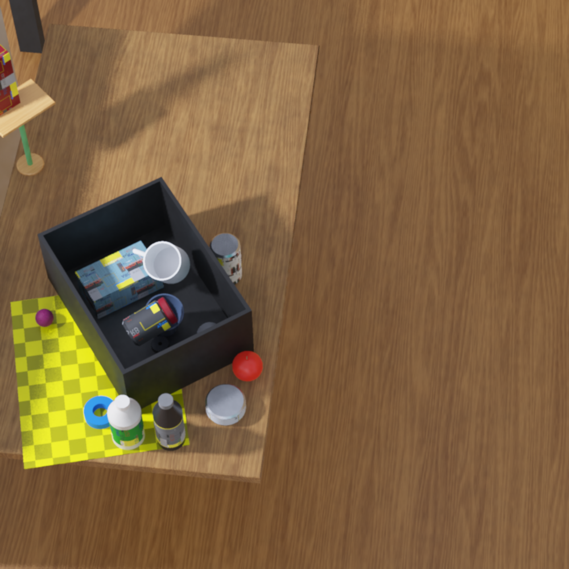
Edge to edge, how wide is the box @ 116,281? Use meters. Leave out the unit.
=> 0.14
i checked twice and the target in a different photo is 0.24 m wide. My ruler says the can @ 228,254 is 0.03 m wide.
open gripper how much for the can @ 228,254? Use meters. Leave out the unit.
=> 0.03
